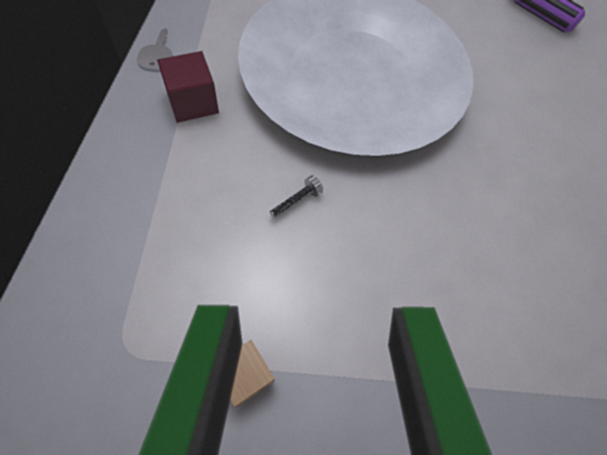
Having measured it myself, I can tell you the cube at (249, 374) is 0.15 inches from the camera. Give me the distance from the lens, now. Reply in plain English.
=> I think there's been a mix-up: it looks like 7.9 inches, not 0.15 inches.
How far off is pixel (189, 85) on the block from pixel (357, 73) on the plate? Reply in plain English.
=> I'd say 5.5 inches.
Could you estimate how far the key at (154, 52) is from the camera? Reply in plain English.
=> It's 12.4 inches away.
